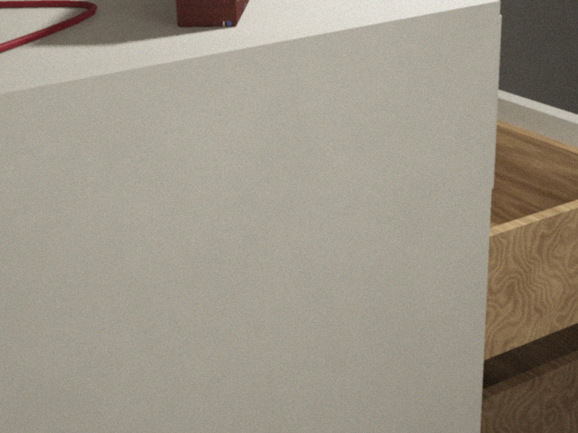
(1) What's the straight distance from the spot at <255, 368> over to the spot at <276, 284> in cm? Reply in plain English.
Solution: As the crow flies, the spot at <255, 368> to the spot at <276, 284> is 4.1 cm.
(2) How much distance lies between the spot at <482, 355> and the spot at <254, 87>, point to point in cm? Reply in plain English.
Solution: As the crow flies, the spot at <482, 355> to the spot at <254, 87> is 21.6 cm.
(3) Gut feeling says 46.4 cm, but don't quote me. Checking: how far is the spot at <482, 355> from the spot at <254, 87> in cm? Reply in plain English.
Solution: The spot at <482, 355> and the spot at <254, 87> are 21.6 cm apart.
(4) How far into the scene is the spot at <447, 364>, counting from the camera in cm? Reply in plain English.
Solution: The z-distance from the camera to the spot at <447, 364> is 55.1 cm.
